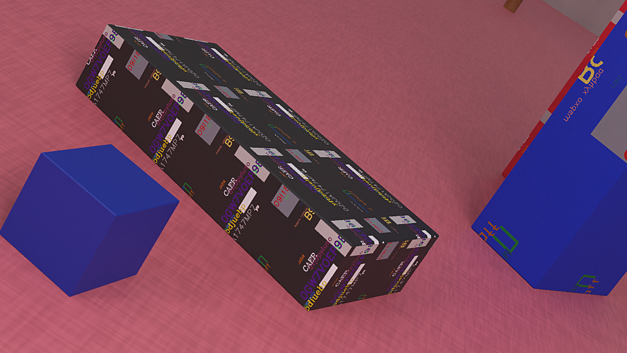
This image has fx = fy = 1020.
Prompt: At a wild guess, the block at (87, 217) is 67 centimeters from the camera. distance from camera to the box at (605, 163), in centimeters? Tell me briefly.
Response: Close to 60.7 centimeters.

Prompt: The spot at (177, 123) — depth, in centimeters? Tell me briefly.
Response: Its depth is about 47.2 centimeters.

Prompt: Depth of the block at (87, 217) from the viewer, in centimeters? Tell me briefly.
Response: Estimated at 34 centimeters.

